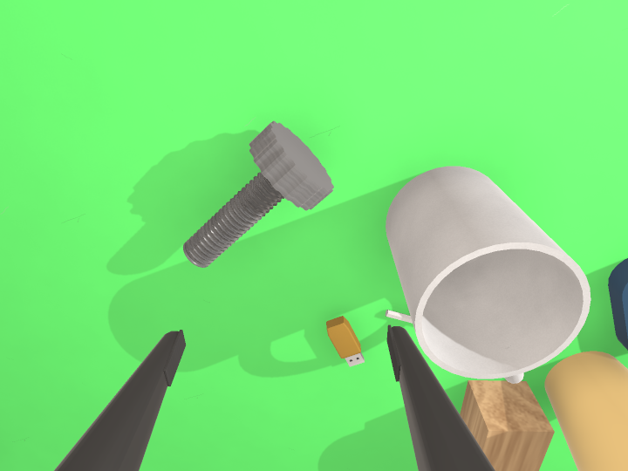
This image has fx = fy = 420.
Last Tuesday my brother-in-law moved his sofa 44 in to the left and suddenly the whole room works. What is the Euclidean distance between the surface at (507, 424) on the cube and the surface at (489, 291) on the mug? As the crow flies, the surface at (507, 424) on the cube to the surface at (489, 291) on the mug is 4.5 in.
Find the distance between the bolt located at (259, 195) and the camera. The camera sees the bolt located at (259, 195) at a depth of 8.8 in.
